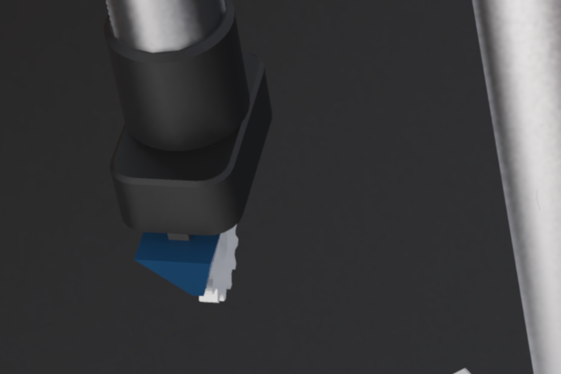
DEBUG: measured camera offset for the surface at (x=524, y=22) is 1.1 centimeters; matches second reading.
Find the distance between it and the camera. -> About 62.1 centimeters, going by the photo. Is 1.1 centimeters a typo?
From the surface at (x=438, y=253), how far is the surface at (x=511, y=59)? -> approx. 183.8 centimeters
